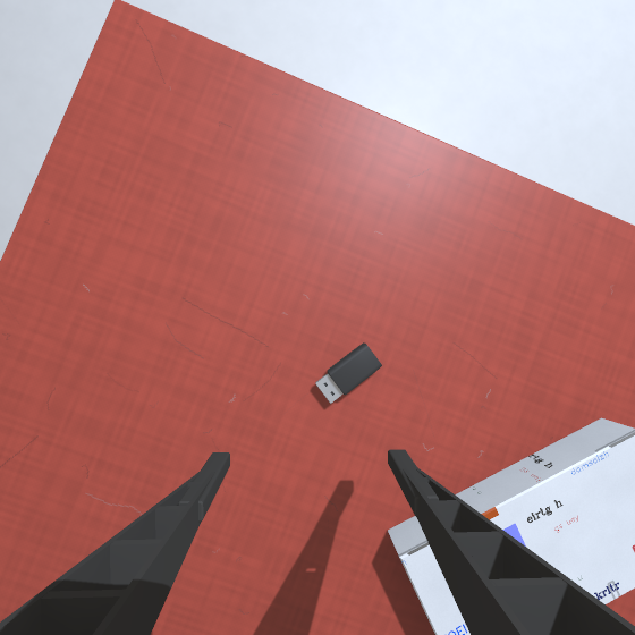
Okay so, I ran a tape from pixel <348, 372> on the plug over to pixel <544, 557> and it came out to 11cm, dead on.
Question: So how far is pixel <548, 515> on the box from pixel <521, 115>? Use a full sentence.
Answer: The segment joining pixel <548, 515> on the box and pixel <521, 115> has a length of 91.2cm.

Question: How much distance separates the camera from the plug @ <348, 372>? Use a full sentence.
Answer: The plug @ <348, 372> is at a depth of 13.6cm.

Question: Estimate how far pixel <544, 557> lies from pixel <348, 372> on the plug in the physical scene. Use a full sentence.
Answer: Measured point to point, pixel <348, 372> on the plug and pixel <544, 557> are 11cm apart.

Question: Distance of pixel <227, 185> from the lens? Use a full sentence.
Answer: Pixel <227, 185> has a depth from the camera of 14.1cm.

